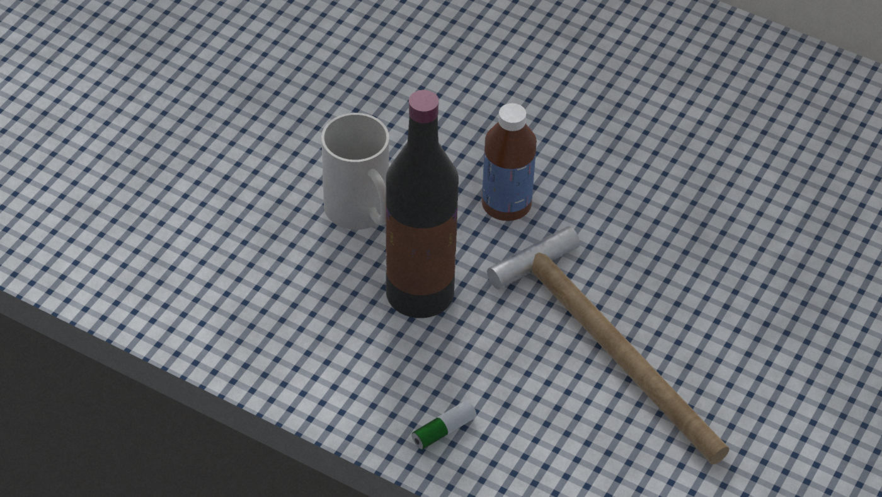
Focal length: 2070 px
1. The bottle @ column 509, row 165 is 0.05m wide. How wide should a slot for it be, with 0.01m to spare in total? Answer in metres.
0.06m
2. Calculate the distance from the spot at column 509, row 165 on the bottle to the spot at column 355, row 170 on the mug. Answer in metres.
0.15m
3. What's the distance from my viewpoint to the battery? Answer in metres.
1.92m
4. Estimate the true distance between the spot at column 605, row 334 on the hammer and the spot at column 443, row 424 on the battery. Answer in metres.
0.19m
